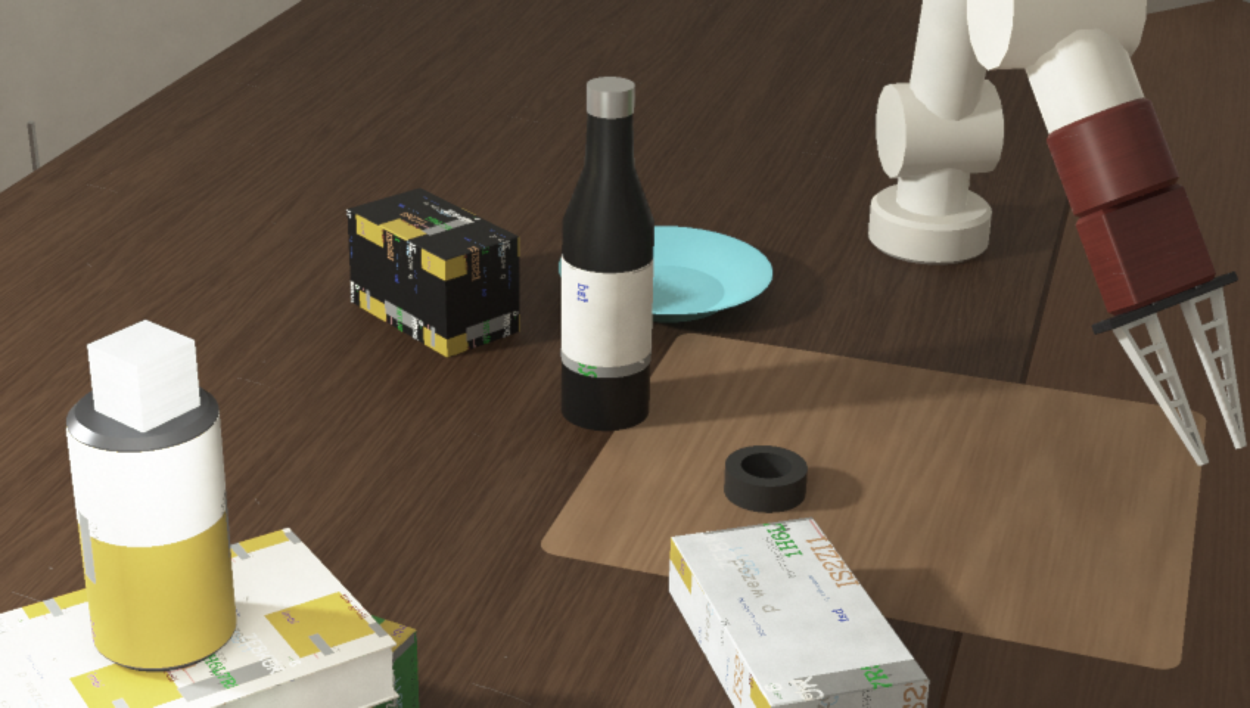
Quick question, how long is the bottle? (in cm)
23.5 cm
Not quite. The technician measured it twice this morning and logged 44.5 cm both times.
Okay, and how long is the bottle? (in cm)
44.5 cm
